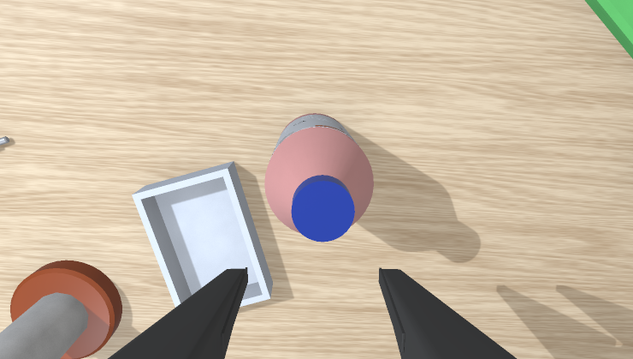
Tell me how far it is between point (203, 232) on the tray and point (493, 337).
Roughly 29.5 cm.
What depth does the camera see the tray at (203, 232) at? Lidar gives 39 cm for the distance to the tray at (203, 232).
39 cm.
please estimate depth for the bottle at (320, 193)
Roughly 20.5 cm.
